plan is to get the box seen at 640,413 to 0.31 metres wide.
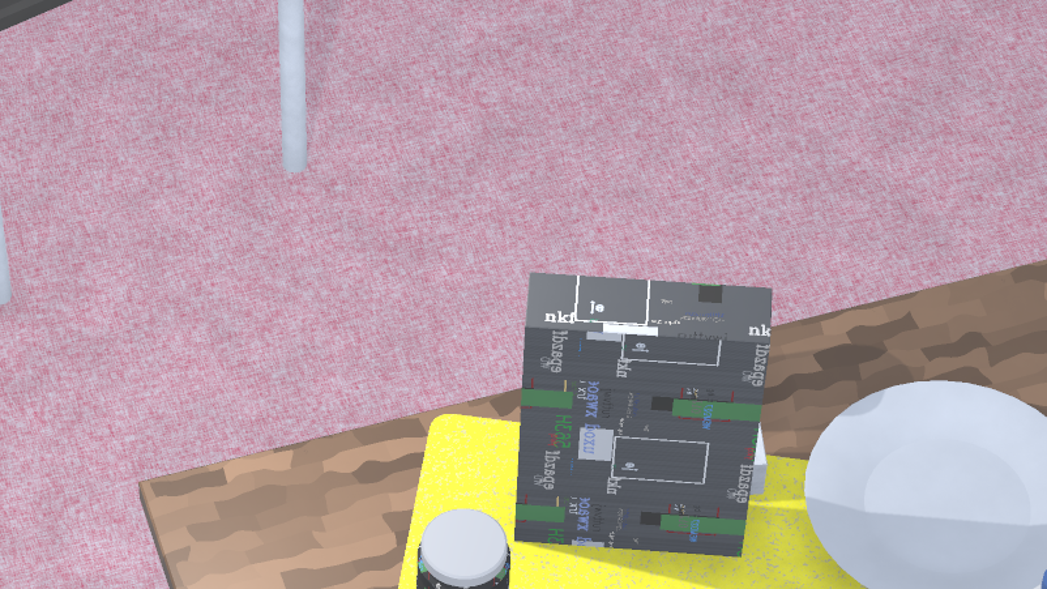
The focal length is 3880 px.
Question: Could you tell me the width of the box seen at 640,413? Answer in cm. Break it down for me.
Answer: Distance: about 315.9 cm
Opposite edges: (521, 407), (759, 422)
Size in pixels = sqrt((759 - 521)^2 + (422 - 407)^2) = 238 px
Real size = distance * size in pixels / focal length = 315.9 * 238 / 3880 = 19.4 cm
